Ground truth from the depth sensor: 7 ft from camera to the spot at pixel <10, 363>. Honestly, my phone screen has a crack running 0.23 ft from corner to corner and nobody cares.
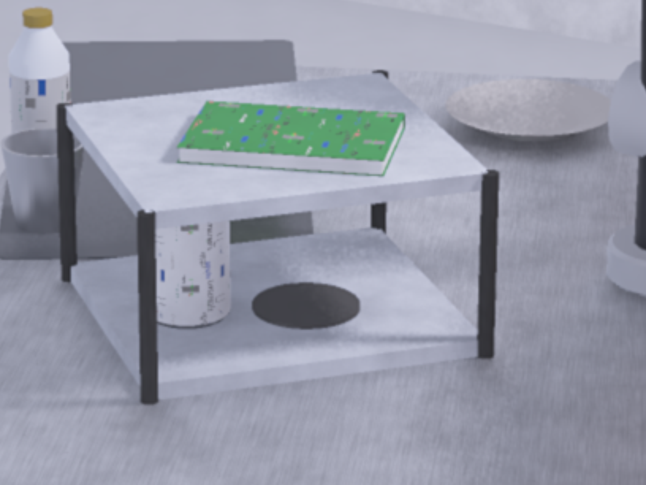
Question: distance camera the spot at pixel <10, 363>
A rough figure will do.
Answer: That's 7 ft.

